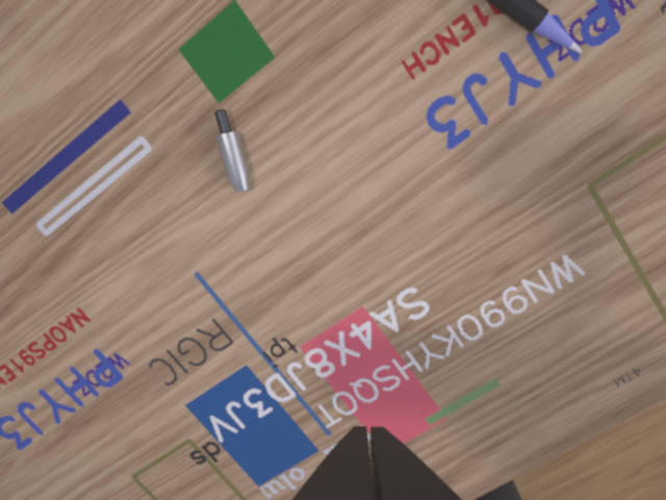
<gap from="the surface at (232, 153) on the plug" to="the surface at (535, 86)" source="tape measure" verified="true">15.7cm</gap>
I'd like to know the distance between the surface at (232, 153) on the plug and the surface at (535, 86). 15.7cm.
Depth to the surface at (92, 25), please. 21.8cm.
